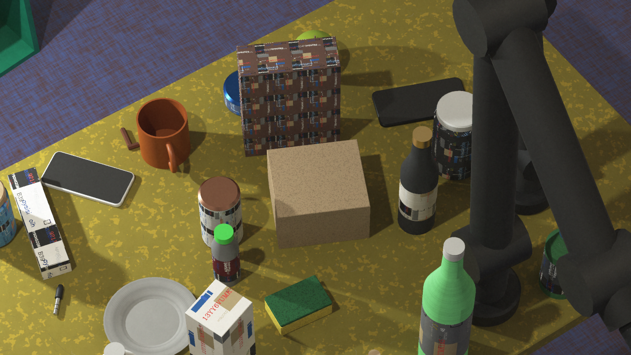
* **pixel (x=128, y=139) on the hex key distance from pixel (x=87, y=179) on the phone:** 0.1m
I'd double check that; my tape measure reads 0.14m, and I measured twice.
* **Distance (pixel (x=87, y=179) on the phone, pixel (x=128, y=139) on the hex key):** 0.14m
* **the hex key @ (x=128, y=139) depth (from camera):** 4.05m
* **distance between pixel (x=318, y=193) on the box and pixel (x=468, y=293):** 0.49m
